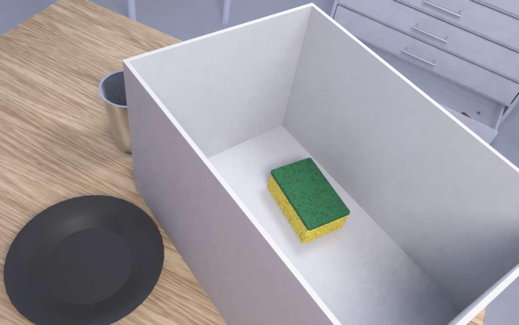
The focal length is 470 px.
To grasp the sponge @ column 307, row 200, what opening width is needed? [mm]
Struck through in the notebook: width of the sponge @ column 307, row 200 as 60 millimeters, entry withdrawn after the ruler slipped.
75 millimeters
